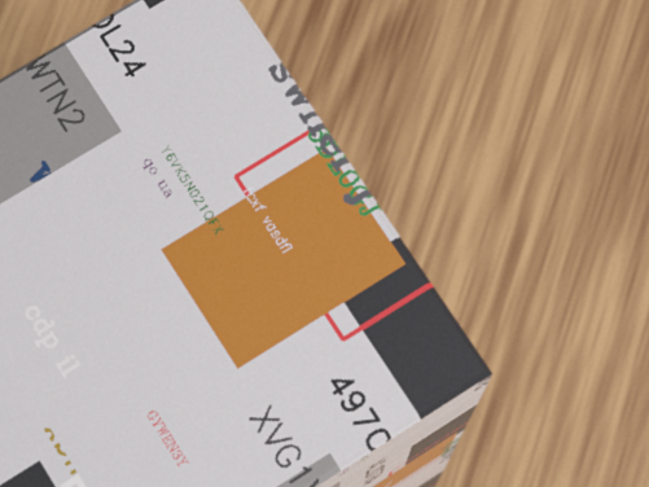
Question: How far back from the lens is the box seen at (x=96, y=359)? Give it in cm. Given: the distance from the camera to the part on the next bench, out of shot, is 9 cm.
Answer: 22.1 cm

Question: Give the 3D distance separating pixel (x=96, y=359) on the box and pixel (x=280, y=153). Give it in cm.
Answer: 3.6 cm

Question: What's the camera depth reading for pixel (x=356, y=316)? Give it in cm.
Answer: 22.3 cm

